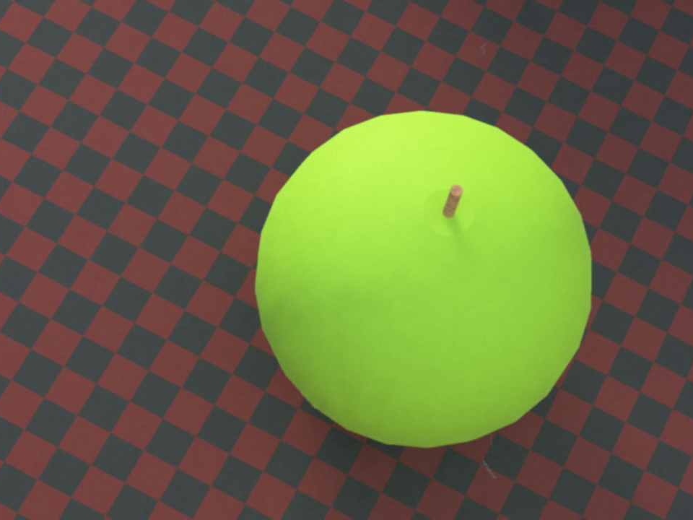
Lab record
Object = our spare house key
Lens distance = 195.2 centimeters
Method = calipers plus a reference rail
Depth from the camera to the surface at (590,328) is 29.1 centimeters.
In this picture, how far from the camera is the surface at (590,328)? 29.1 centimeters
